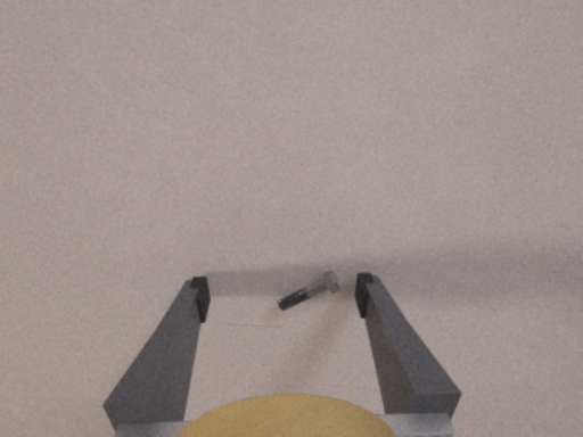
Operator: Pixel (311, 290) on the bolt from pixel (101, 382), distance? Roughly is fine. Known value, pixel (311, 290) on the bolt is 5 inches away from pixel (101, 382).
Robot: 5 inches
